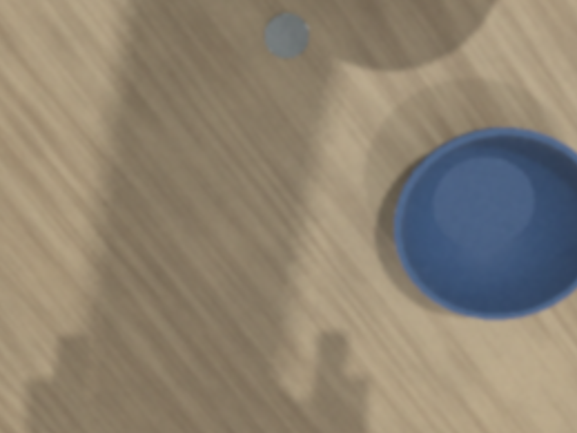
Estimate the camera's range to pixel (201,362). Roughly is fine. Around 38 cm.
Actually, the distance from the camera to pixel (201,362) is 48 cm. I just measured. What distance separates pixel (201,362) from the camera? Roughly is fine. 48 cm.
